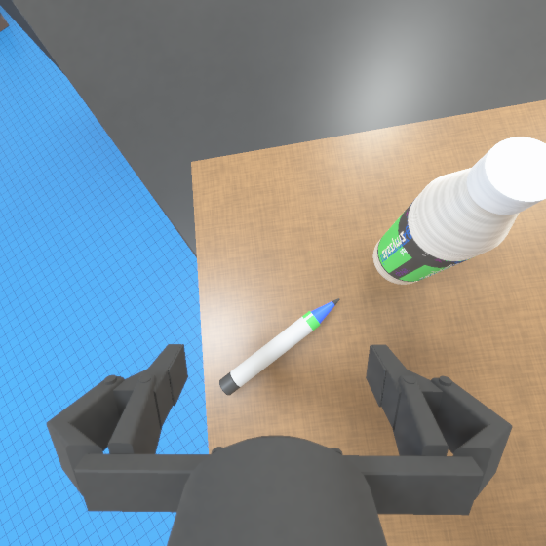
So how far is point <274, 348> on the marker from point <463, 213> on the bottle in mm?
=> 162 millimeters
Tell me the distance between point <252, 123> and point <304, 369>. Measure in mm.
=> 262 millimeters
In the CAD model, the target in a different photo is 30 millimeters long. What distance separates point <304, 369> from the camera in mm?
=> 236 millimeters
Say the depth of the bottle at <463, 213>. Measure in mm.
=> 132 millimeters
